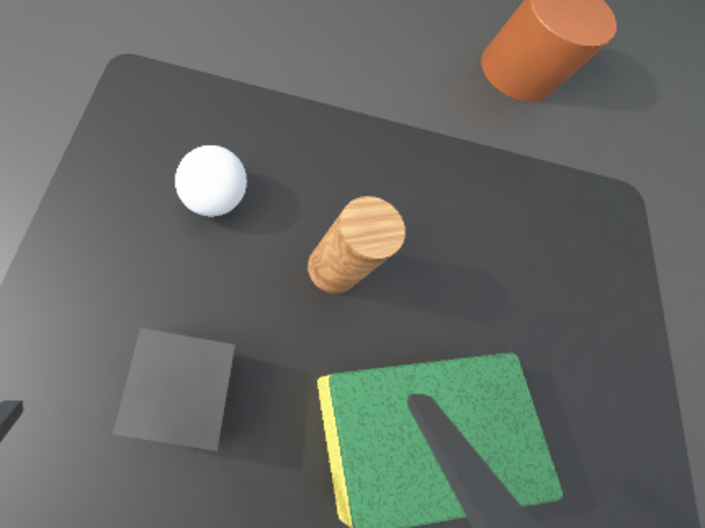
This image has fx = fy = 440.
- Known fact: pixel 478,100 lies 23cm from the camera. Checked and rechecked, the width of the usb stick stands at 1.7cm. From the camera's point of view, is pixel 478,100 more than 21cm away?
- Yes.
